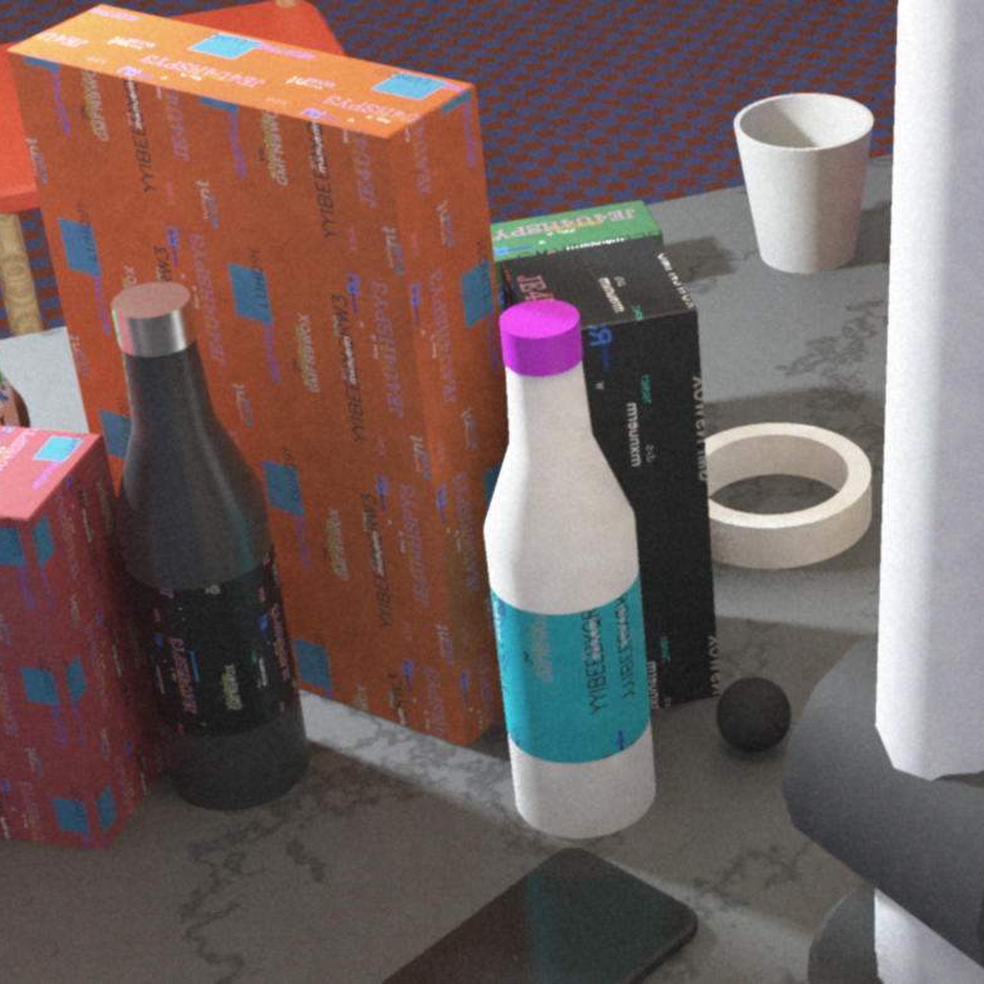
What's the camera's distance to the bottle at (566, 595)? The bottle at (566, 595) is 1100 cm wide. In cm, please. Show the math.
1100 cm can't be right, so I'll go by the picture.
True span ~ 5.9 cm
Opposite edges: (489, 574), (637, 562)
Apparent span = sqrt((637 - 489)**2 + (574 - 562)**2) = 148 px
Focal length ~ 2450 px
Depth = focal length * true span / apparent span = 2450 * 5.9 / 148 = 97.7 cm
